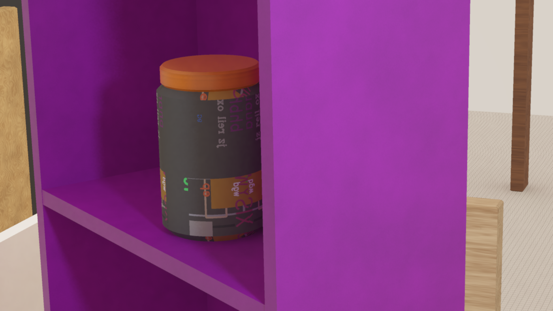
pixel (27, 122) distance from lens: 302.8 cm.
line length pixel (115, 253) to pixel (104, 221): 15.5 cm.
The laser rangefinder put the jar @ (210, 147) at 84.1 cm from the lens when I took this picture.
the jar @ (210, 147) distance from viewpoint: 84.1 cm.
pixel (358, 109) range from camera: 74.1 cm.
